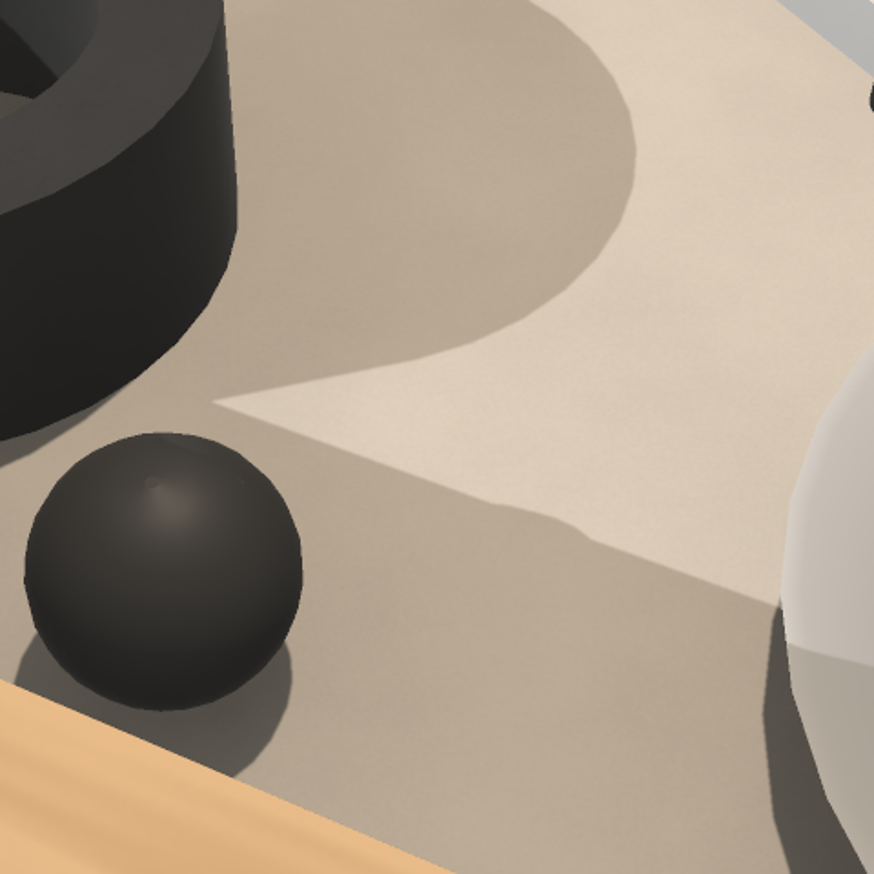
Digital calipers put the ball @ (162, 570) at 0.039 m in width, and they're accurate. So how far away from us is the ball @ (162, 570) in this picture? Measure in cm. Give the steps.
Real size ≈ 3.9 cm, as given
Opposite edges: (65, 669), (262, 472)
Size in the image = √((262 − 65)² + (669 − 472)²) = 279 px
Focal length ≈ 1960 px
Depth = focal length × real size / size in the image = 1960 × 3.9 / 279 = 27.4 cm
